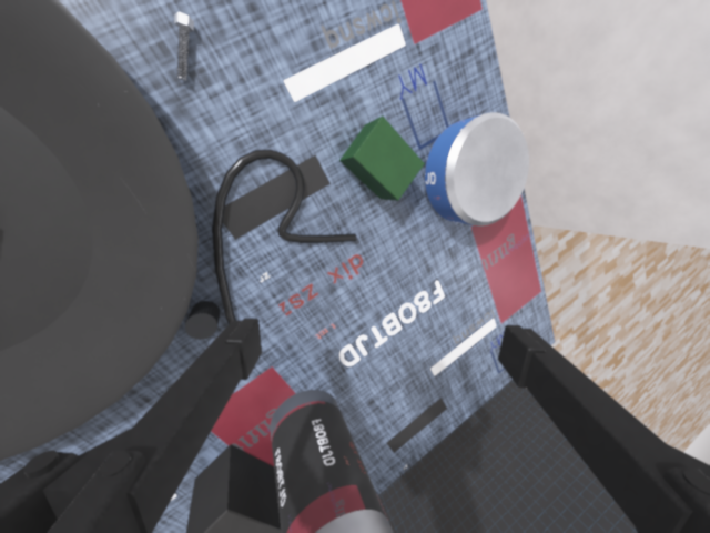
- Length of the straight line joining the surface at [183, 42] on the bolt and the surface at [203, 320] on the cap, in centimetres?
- Estimated: 15.9 cm.
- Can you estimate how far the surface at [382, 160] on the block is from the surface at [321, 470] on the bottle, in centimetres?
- About 20.6 cm apart.
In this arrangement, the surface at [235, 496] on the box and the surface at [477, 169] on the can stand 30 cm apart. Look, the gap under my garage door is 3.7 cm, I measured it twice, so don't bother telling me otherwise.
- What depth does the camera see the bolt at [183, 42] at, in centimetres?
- It's 15 cm away.
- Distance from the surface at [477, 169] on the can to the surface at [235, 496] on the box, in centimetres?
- Straight line: 30 cm.
